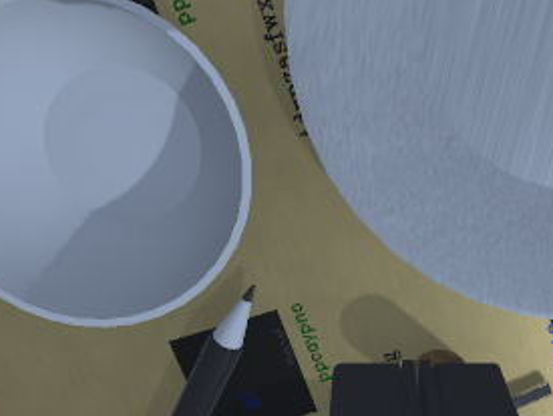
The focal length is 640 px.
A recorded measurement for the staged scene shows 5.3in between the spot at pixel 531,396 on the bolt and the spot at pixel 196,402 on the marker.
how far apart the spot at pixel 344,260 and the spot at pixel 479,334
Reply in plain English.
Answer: It comes to 2.5in.
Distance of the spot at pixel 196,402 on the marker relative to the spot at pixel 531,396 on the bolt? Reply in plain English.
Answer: Straight line: 5.3in.
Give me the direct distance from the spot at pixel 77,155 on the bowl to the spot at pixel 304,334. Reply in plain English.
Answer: 4.4in
